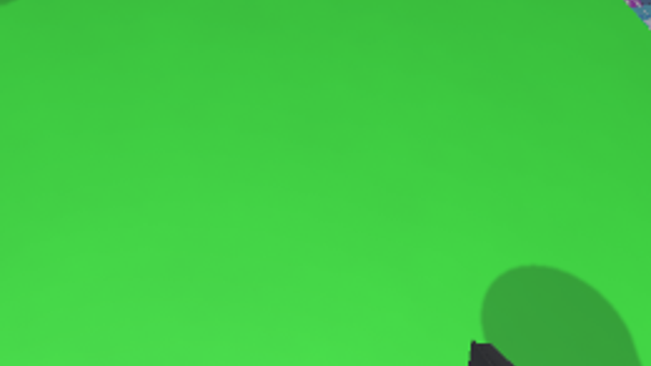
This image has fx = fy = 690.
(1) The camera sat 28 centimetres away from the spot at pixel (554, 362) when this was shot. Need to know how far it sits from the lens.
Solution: 28 centimetres
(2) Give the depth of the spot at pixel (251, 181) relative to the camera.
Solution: ~28.8 centimetres
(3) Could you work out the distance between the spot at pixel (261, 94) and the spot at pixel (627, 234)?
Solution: ~16.8 centimetres
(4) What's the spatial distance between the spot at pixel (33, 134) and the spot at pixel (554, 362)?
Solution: ~22.3 centimetres
